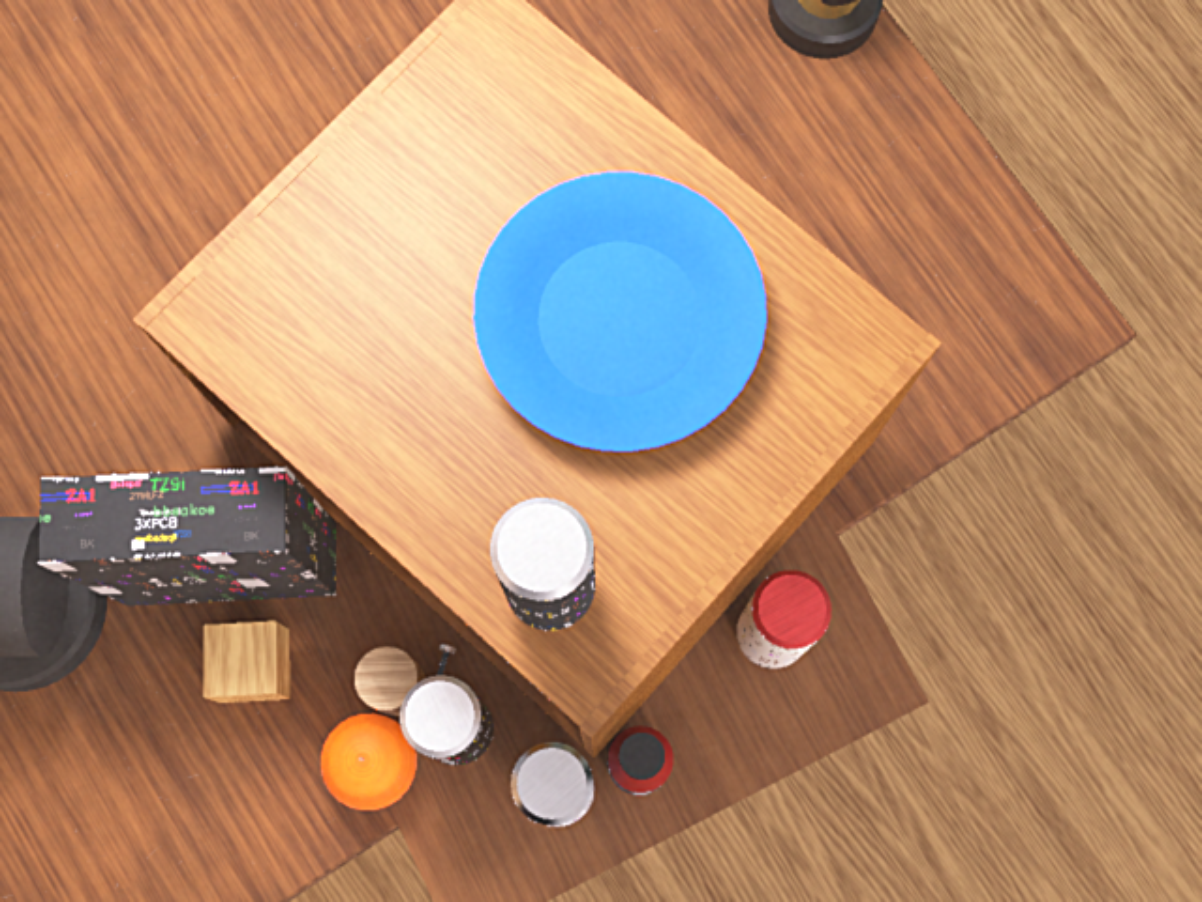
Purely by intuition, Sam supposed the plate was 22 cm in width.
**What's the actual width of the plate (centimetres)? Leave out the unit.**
17.4

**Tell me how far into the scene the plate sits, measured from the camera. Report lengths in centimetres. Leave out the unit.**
98.4

